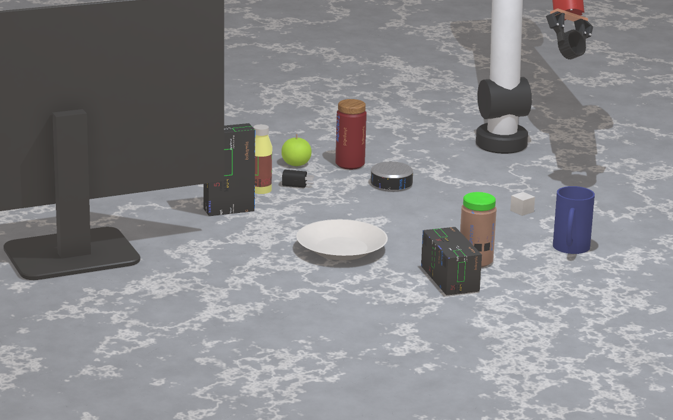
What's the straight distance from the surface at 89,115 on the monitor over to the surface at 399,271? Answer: 0.62 m
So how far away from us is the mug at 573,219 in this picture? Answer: 3.29 m
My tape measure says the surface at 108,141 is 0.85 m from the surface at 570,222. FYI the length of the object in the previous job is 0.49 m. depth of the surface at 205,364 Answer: 2.88 m
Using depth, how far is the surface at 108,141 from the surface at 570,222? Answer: 0.85 m
